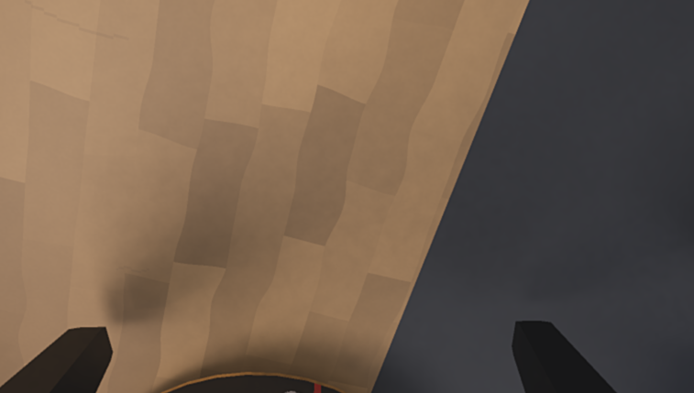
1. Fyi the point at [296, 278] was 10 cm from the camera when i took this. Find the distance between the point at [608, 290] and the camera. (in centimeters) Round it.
10 cm
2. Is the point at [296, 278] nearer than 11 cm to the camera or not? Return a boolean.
true
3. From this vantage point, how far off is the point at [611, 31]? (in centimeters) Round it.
8 cm
